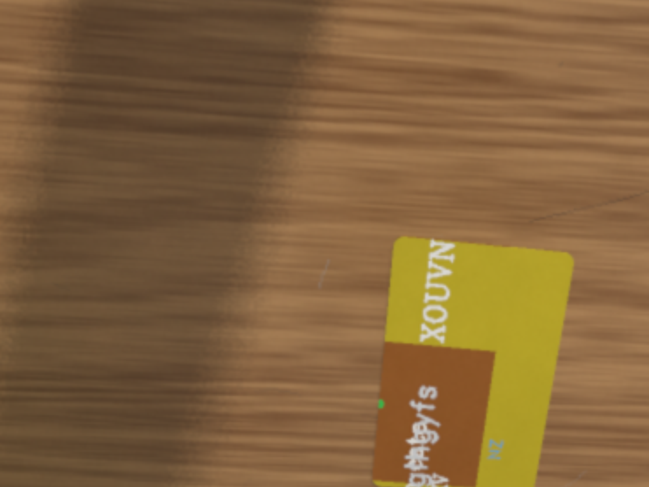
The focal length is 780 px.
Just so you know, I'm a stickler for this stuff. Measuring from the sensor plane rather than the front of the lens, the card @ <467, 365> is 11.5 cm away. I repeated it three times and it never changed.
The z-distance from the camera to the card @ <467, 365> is 11.5 cm.
